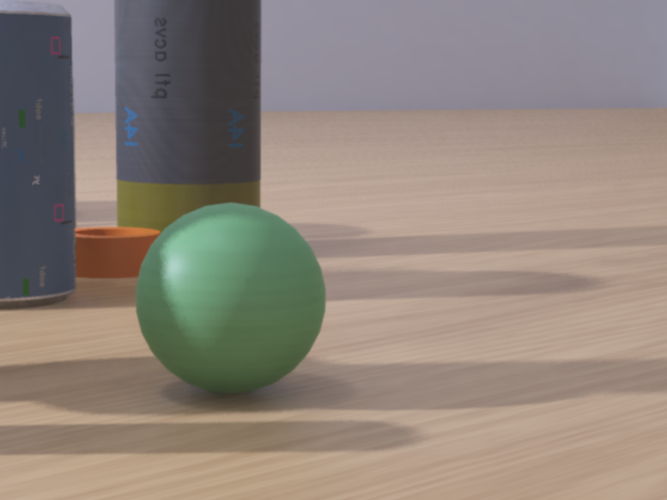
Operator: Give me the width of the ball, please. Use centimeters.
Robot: ~5 centimeters
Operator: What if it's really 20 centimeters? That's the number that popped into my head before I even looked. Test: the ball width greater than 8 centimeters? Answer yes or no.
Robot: no
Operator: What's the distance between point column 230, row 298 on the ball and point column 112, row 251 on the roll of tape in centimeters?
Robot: ~28 centimeters
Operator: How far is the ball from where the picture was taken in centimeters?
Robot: ~40 centimeters
